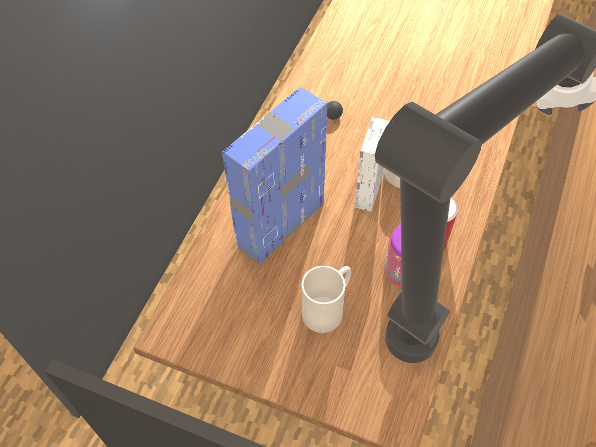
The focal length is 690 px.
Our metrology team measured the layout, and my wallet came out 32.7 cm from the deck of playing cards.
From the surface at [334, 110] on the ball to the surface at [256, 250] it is 39 cm.
